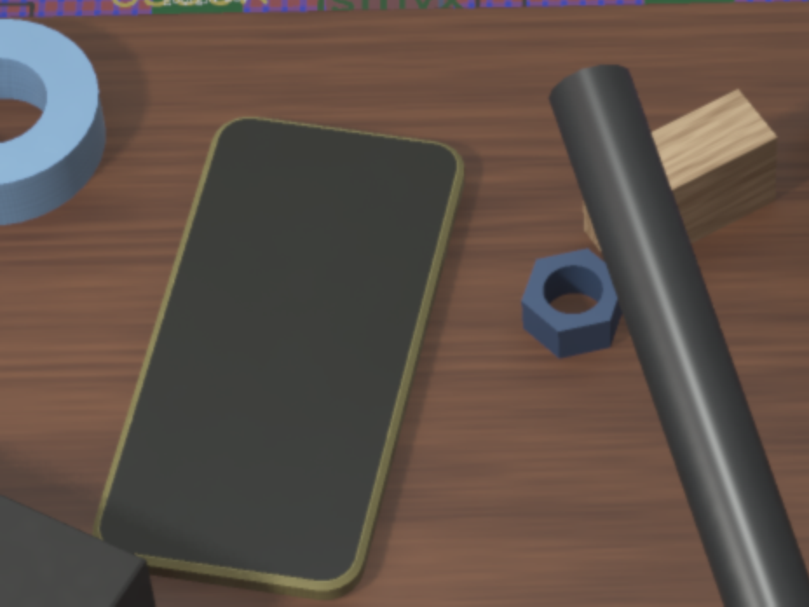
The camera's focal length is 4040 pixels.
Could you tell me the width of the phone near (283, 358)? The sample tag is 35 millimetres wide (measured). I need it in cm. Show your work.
Depth ≈ 112.2 cm
Opposite edges: (157, 322), (410, 388)
Apparent size = √((410 − 157)² + (388 − 322)²) = 261 px
Physical size = depth × apparent size / focal length = 112.2 × 261 / 4040 = 7.2 cm
